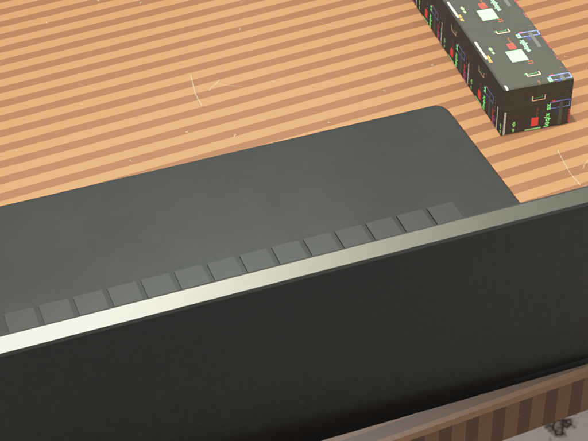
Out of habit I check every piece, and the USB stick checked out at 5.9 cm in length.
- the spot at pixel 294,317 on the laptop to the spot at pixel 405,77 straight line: 44 cm
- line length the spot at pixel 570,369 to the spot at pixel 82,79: 39 cm
